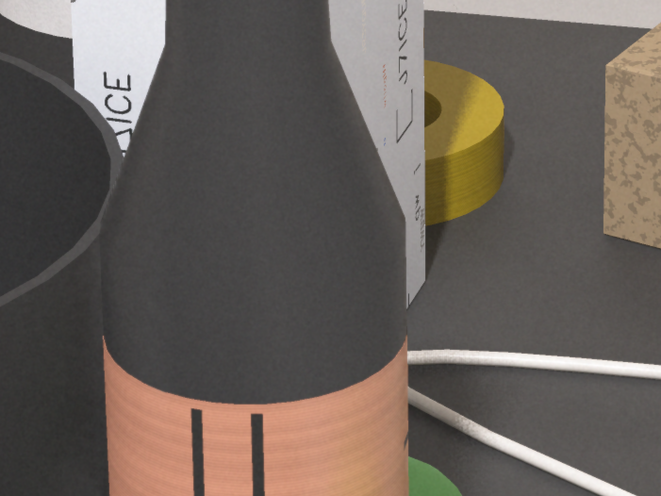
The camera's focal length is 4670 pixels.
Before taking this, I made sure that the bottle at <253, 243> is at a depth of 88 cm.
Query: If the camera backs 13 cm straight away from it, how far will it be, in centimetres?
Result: 101 cm
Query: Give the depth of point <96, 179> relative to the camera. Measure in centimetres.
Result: 105.2 cm
